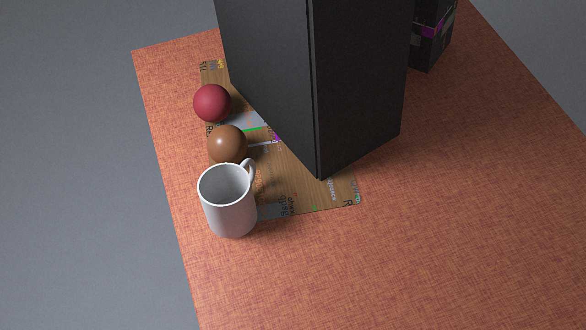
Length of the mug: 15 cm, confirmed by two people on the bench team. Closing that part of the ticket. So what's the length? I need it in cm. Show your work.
Real span ≈ 15.0 cm (as stated)
Answer: 15.0 cm
